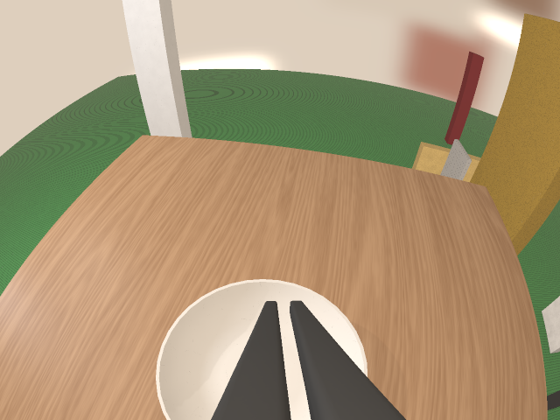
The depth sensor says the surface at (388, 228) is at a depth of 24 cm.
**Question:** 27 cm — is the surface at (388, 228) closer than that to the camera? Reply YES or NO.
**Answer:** YES

